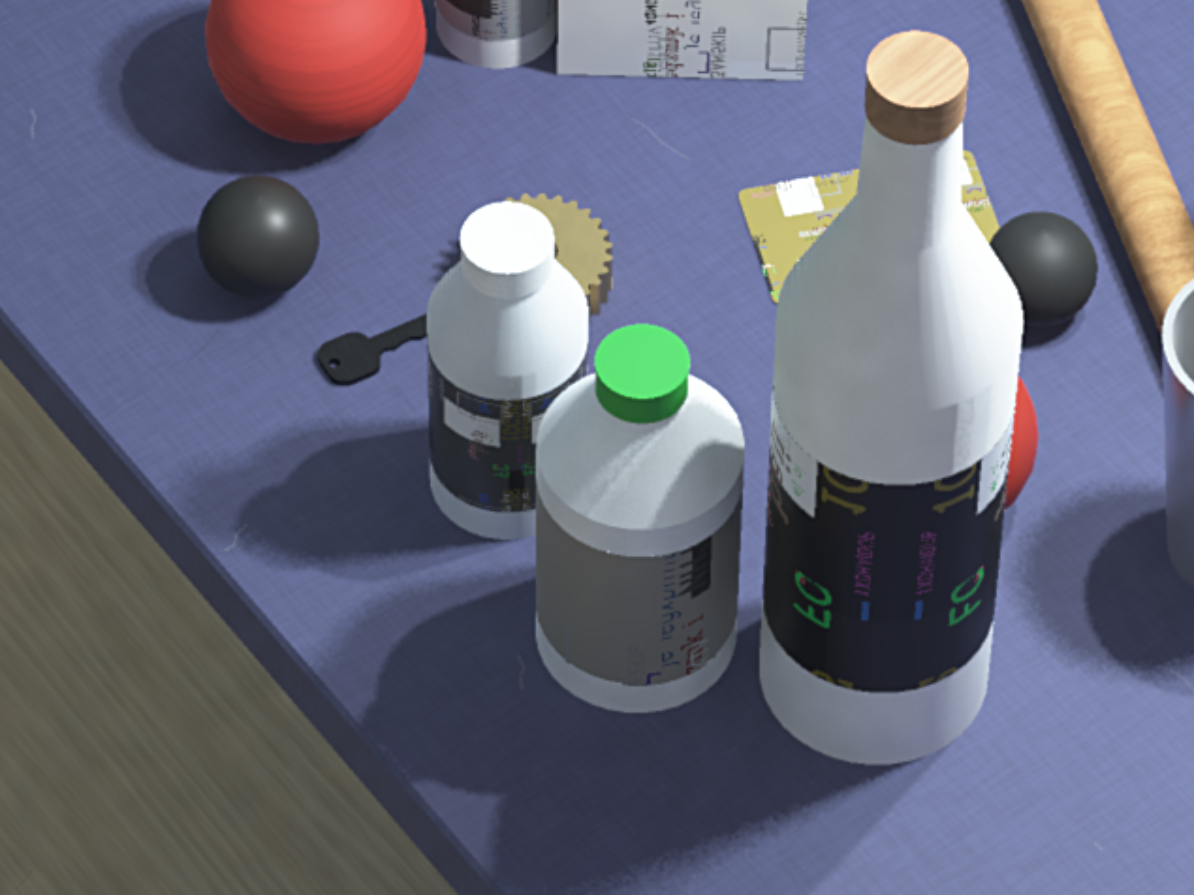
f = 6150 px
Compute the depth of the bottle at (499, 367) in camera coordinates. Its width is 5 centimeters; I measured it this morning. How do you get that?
Physical span = 5.0 cm (from the question)
Opposite edges: (427, 371), (585, 371)
Span in the image = 585 - 427 = 158 px
Distance = focal length * physical span / span in the image = 6150 * 5.0 / 158 = 194.6 cm
